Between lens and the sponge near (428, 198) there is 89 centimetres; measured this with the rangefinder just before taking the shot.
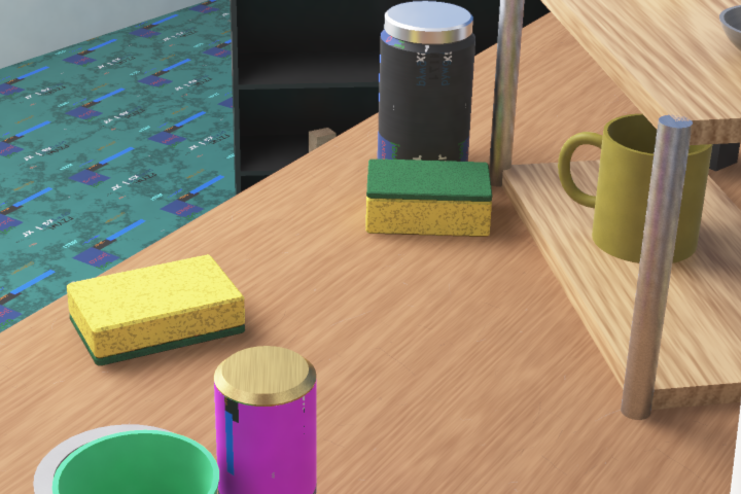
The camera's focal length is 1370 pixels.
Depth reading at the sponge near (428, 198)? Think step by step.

Depth: about 89.0 cm (your figure)
There's nothing to calculate: the depth is 89.0 cm.
